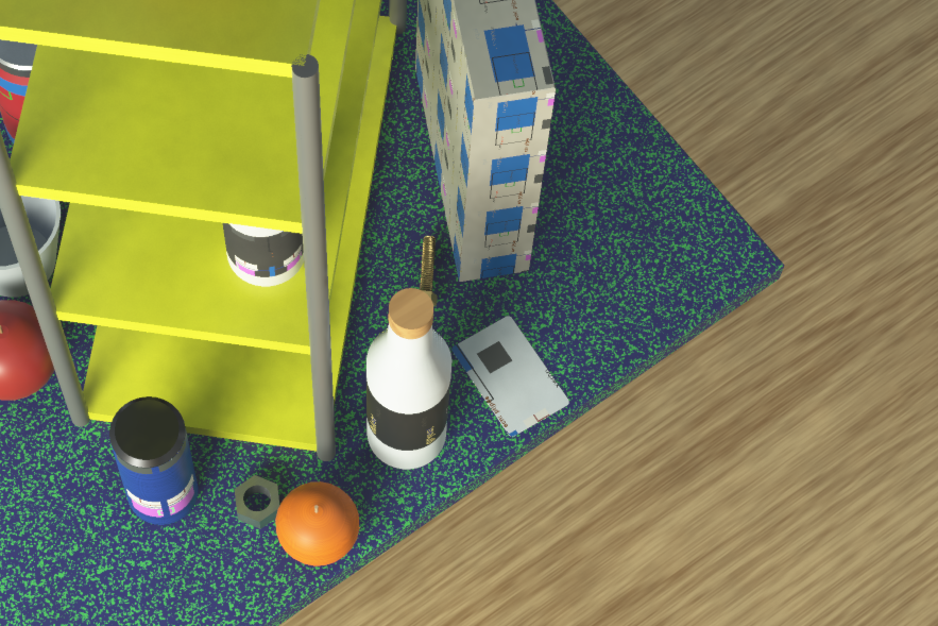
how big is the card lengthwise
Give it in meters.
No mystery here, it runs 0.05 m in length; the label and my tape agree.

0.05 m

